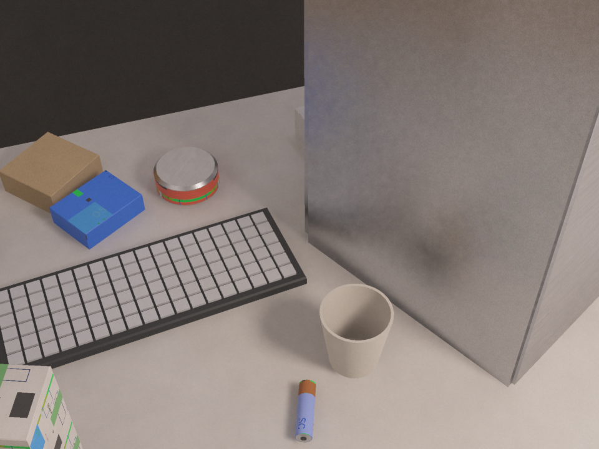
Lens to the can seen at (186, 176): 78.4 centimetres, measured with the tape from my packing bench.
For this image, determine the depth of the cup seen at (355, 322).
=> Approx. 67.3 centimetres
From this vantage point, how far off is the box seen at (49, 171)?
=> Approx. 78.7 centimetres
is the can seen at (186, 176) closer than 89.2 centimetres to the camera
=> Yes
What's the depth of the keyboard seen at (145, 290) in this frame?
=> Approx. 70.7 centimetres
